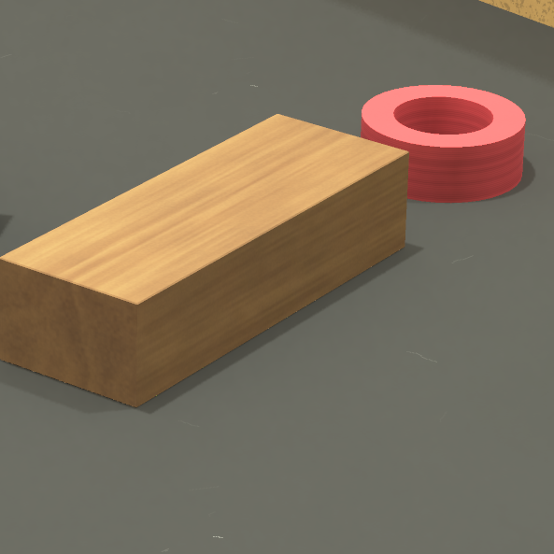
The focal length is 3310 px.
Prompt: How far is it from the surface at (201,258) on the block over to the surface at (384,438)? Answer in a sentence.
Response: The Euclidean distance from the surface at (201,258) on the block to the surface at (384,438) measures 75 mm.

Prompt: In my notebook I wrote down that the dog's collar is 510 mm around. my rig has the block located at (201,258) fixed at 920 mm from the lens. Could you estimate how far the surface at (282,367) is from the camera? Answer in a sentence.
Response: The z-distance from the camera to the surface at (282,367) is 931 mm.

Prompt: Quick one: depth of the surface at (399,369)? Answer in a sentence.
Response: The depth of the surface at (399,369) is 932 mm.

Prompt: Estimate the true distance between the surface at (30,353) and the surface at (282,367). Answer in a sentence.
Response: A straight line from the surface at (30,353) to the surface at (282,367) would be 71 mm long.

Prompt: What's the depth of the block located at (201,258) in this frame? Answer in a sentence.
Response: Measured from the camera, the block located at (201,258) is 920 mm away.

